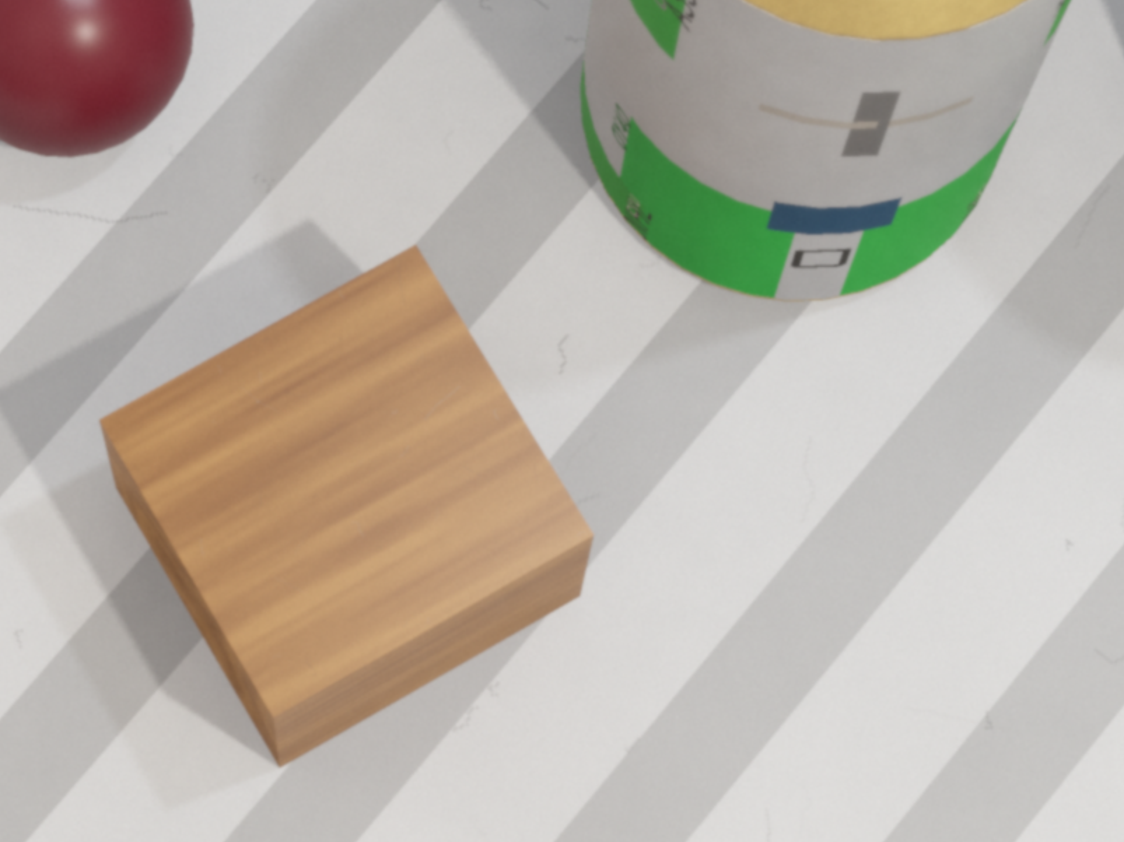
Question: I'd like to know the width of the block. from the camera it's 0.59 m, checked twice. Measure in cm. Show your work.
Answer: Distance = 59.0 cm (as stated)
Opposite edges: (181, 598), (515, 407)
Apparent size = √((515 - 181)² + (598 - 407)²) = 385 px
Focal length ≈ 4080 px
Physical size = distance × apparent size / focal length = 59.0 × 385 / 4080 = 5.6 cm
